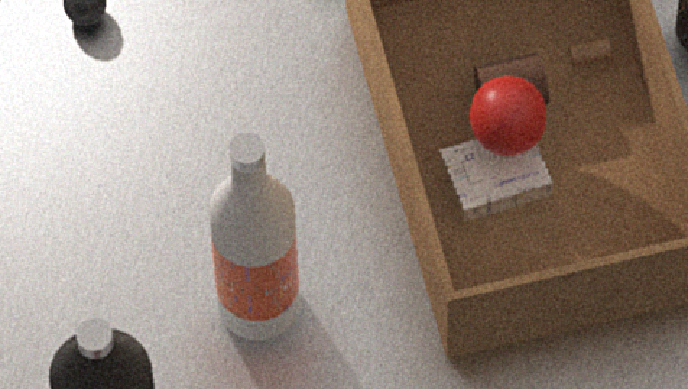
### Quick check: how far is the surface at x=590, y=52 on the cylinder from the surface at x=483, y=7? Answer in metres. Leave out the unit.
0.12

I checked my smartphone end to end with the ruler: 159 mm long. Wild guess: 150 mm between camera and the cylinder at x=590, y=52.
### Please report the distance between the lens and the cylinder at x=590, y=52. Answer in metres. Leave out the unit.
3.76

